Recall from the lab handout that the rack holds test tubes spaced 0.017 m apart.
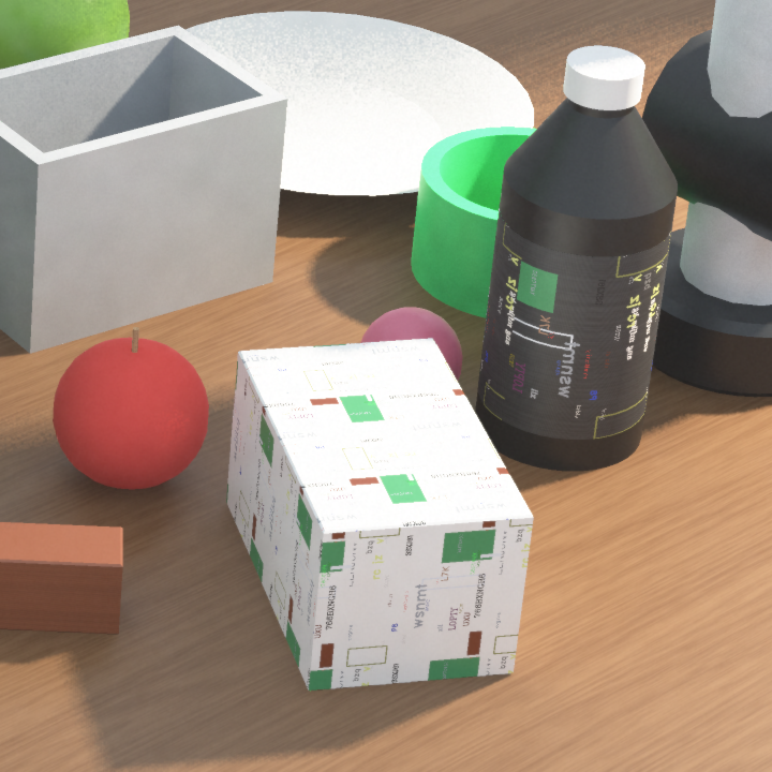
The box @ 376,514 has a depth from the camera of 1.3 m.
